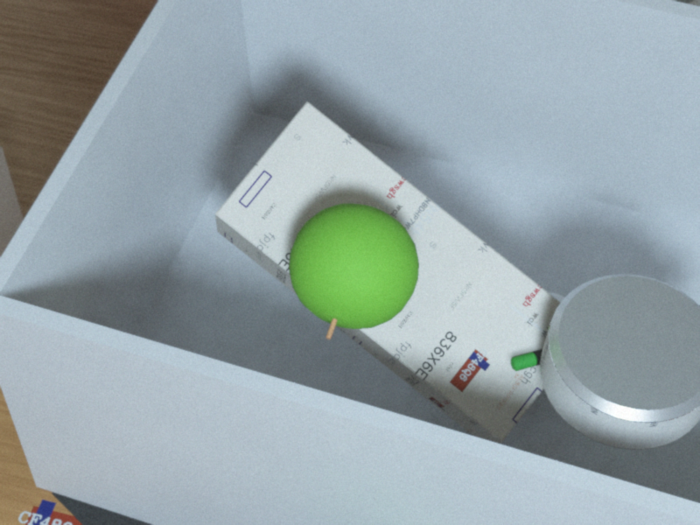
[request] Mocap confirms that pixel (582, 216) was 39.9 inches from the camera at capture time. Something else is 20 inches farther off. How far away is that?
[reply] 59.9 inches
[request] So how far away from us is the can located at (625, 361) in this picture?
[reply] 31.7 inches
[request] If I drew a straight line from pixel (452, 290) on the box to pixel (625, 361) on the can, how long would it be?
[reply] 3.8 inches
